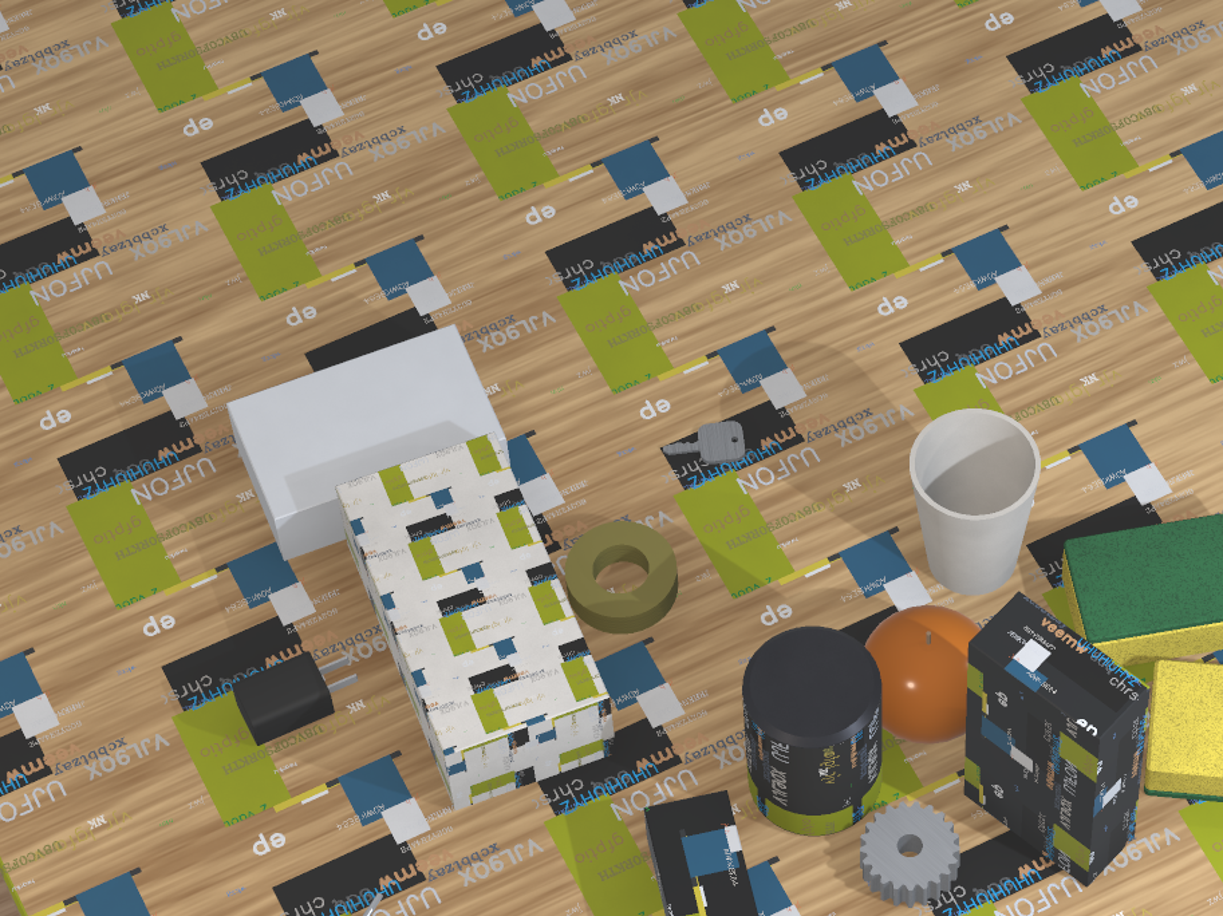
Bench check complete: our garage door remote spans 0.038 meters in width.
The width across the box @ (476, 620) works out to 0.1 meters.
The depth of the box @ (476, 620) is 2.33 meters.
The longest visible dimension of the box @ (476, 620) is 0.2 meters.
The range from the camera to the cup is 2.42 meters.
